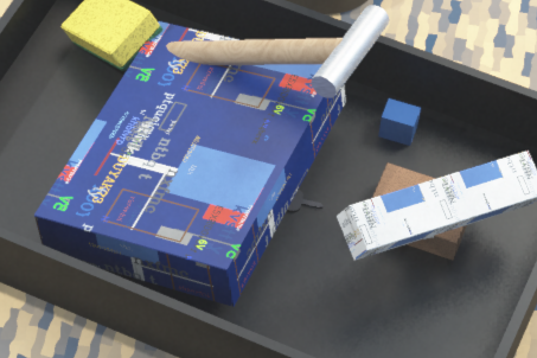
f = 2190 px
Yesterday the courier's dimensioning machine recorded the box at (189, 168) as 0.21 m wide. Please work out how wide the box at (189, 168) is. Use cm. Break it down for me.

Actual size ~ 21.0 cm (your figure)
Answer: 21.0 cm
